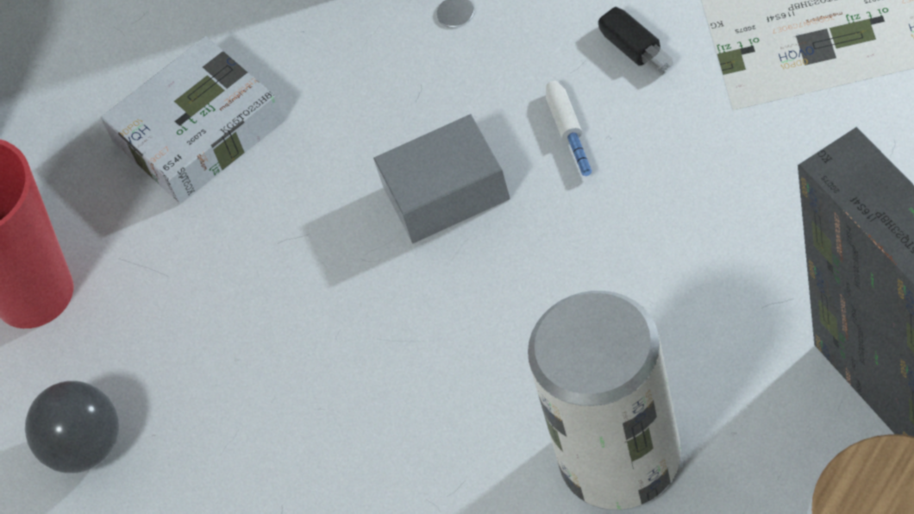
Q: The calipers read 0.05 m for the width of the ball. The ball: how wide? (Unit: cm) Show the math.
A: Real size ≈ 5.0 cm, as given
Answer: 5.0 cm
